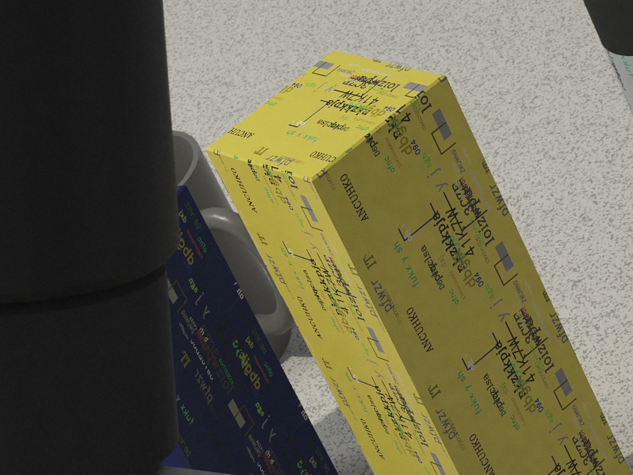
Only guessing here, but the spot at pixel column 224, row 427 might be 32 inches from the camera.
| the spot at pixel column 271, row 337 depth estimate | 50.4 inches. |
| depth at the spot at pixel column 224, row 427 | 42.7 inches. |
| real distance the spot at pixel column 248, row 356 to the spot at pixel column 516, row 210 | 9.6 inches. |
